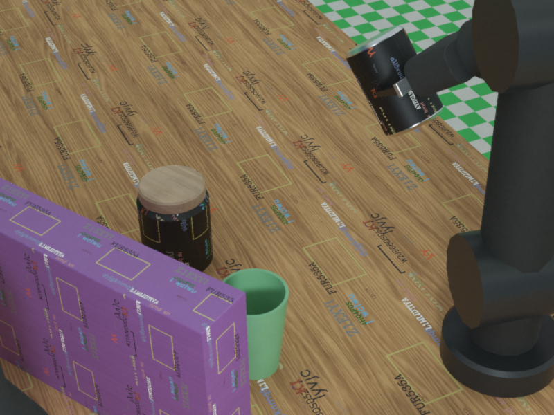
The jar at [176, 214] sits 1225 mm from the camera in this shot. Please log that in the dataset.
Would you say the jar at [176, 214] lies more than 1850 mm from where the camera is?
no
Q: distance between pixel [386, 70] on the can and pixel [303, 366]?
~429 mm
